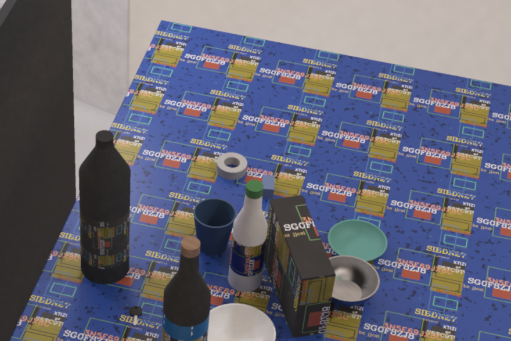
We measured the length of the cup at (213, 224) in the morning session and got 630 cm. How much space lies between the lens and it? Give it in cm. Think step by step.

630 cm can't be right, so I'll go by the picture.
True span ≈ 10.4 cm
Edges: (214, 198), (214, 254)
Span in the image = 254 - 198 = 56 px
Focal length ≈ 1300 px
Distance = focal length × true span / span in the image = 1300 × 10.4 / 56 = 241.4 cm
